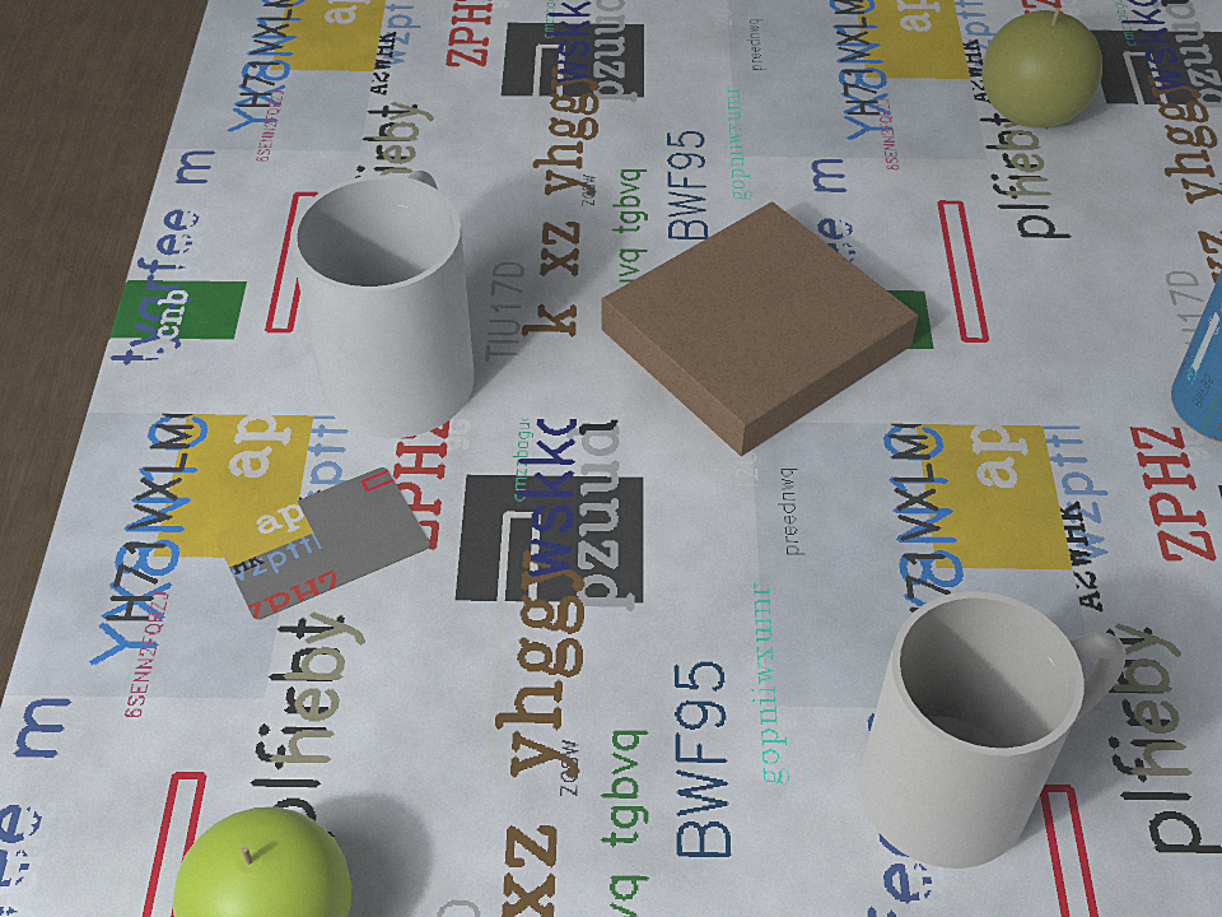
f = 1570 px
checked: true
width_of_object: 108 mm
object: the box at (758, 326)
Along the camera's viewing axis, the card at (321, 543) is 653 mm out.
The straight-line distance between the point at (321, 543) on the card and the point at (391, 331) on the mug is 93 mm.
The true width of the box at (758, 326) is 108 mm.
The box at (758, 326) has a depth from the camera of 703 mm.
